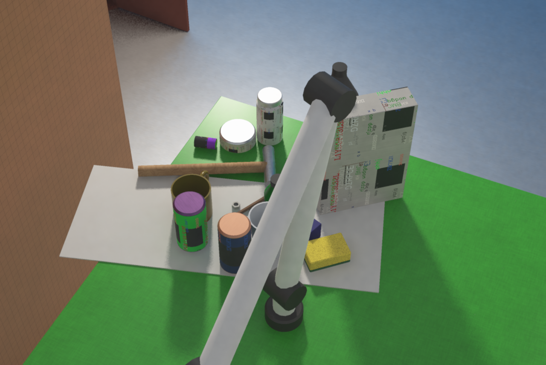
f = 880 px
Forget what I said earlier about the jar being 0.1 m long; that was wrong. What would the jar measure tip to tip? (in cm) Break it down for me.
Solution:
Distance: about 199.1 cm
Opposite edges: (269, 87), (269, 145)
Apparent size = 145 - 87 = 58 px
Physical size = distance * apparent size / focal length = 199.1 * 58 / 880 = 13.1 cm
